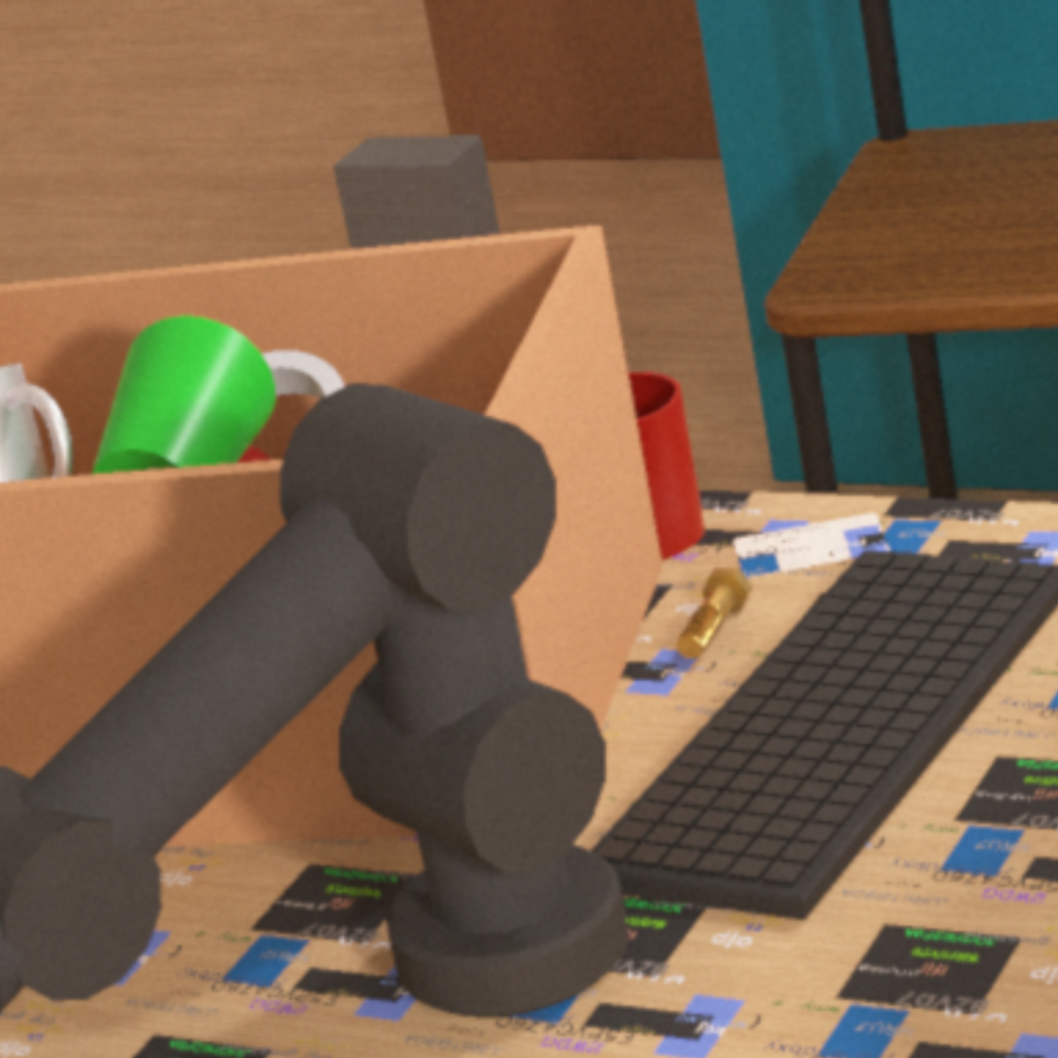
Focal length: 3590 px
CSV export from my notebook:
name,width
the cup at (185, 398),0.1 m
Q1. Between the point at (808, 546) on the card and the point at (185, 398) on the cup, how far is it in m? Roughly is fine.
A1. Going straight from the point at (185, 398) on the cup to the point at (808, 546) on the card covers 0.5 m.

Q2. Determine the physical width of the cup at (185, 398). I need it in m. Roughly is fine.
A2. The width across the cup at (185, 398) works out to 0.1 m.

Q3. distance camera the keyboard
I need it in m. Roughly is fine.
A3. The distance from the camera to the keyboard is 2.1 m.

